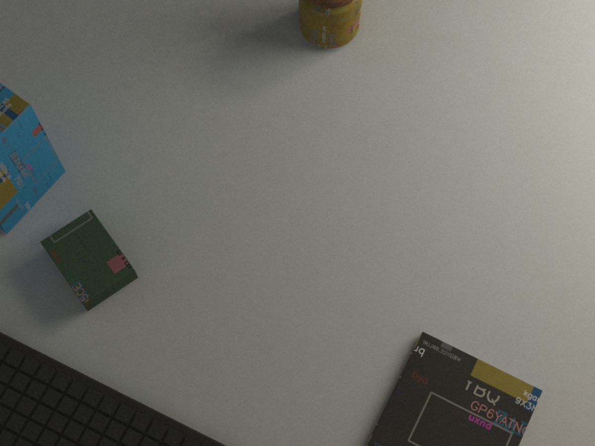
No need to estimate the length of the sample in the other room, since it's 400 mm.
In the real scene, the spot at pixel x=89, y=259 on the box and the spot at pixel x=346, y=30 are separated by 400 mm, point to point.
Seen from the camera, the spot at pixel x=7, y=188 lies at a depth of 1032 mm.
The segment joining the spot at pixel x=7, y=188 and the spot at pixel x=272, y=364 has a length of 337 mm.
